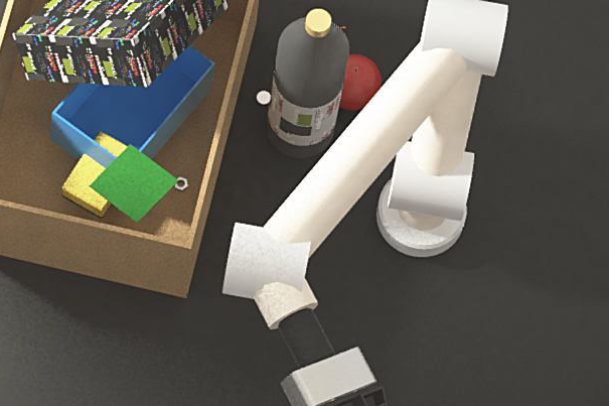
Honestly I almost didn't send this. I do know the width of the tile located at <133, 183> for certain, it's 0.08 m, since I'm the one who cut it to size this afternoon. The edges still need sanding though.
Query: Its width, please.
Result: 0.08 m
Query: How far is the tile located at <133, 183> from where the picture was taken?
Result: ~3.55 m
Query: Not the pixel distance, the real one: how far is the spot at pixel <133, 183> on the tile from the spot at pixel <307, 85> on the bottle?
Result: ~0.26 m
